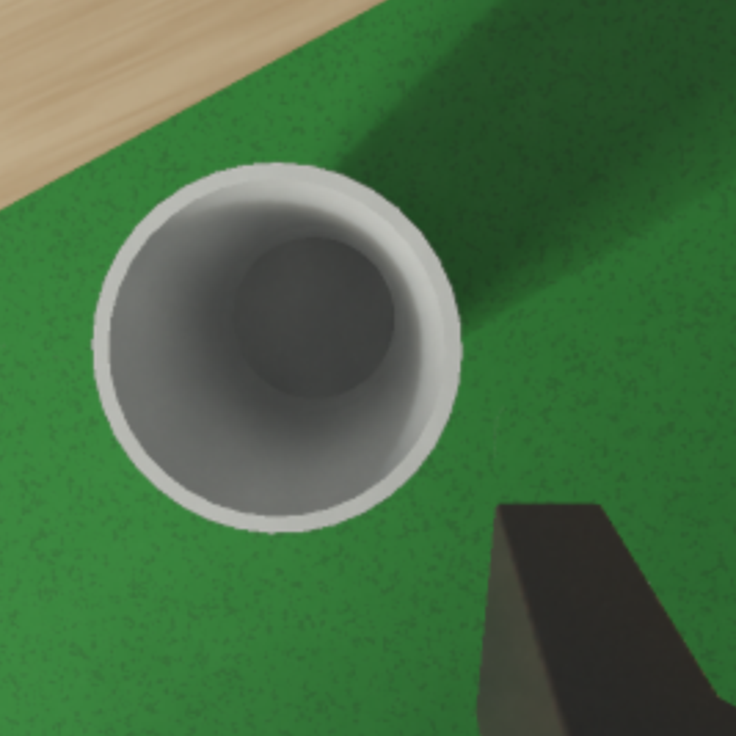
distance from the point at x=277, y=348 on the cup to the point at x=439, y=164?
6.4 centimeters
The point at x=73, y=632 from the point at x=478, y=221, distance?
15.5 centimeters
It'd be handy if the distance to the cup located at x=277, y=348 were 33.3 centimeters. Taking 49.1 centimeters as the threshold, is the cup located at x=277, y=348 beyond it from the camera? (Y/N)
N
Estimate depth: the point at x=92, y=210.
35.3 centimeters
